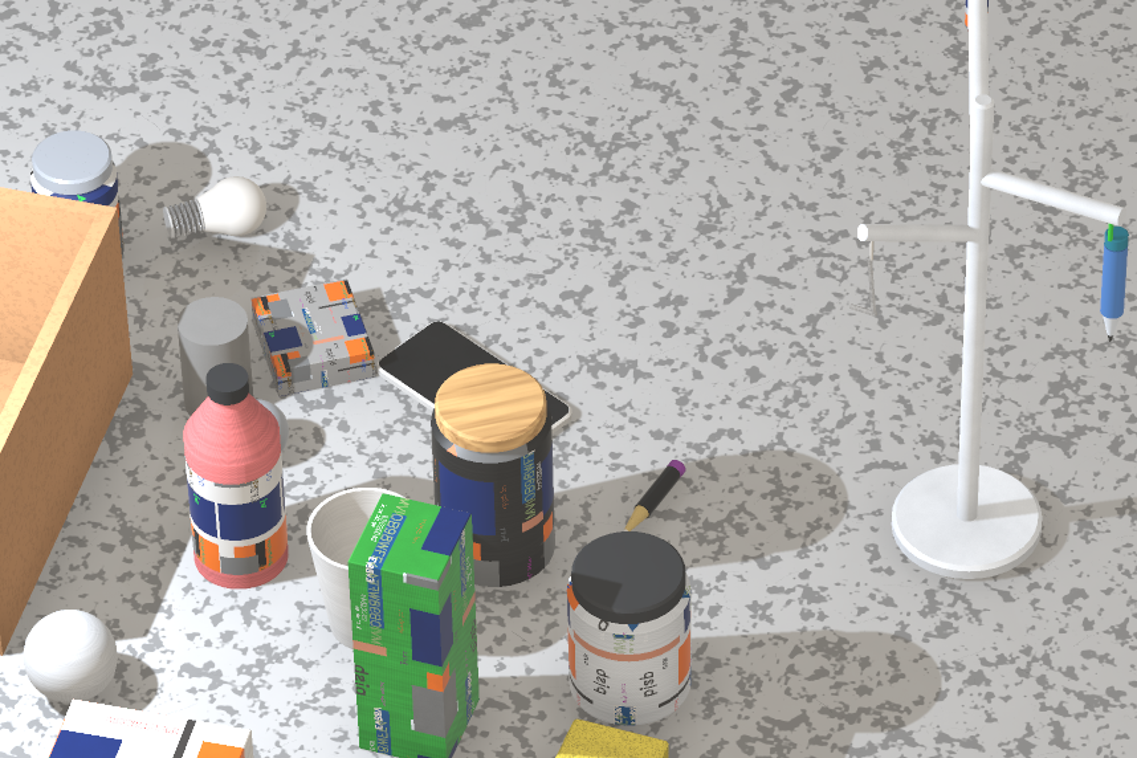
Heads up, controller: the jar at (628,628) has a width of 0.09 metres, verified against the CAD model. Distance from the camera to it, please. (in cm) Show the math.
Physical span = 9.0 cm (from the question)
Edge pixels: (567, 628), (689, 628)
Span in pixels = 689 − 567 = 122 px
Focal length ≈ 6220 px
Depth = focal length × physical span ÷ span in pixels = 6220 × 9.0 ÷ 122 = 458.9 cm
